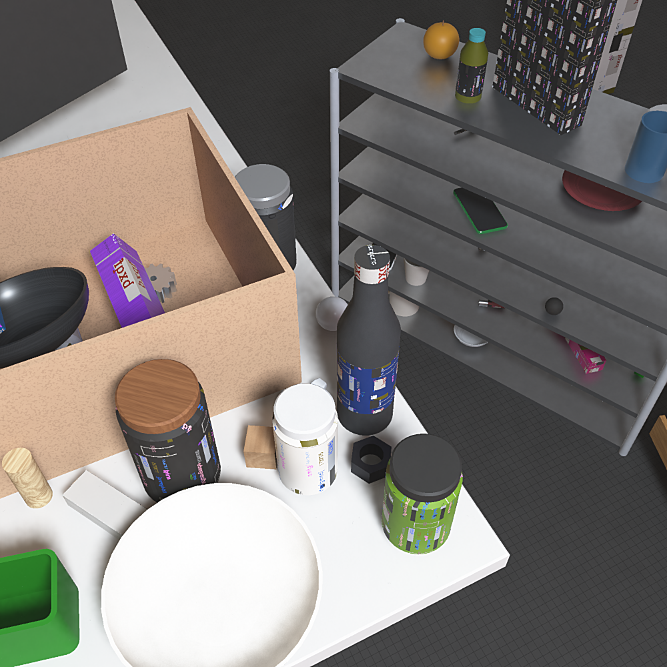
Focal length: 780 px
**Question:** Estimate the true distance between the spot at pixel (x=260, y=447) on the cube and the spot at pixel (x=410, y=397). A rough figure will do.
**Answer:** 48 inches

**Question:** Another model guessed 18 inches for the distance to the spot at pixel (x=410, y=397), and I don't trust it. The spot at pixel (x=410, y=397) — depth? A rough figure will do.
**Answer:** 77 inches

